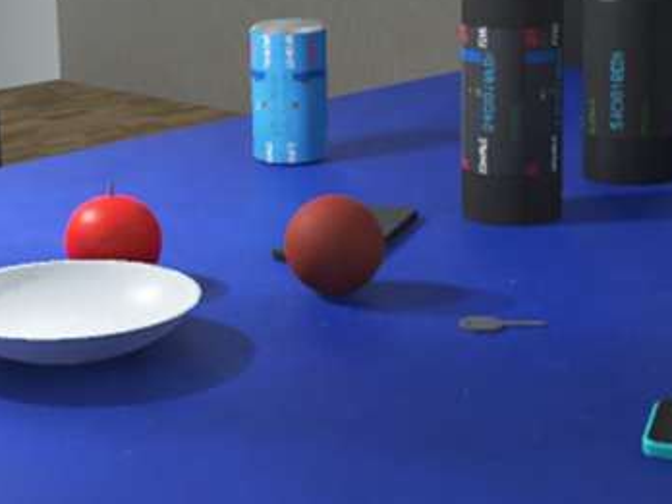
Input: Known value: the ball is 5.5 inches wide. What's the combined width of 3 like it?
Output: Going by the figure you gave, it's 16.5 inches.
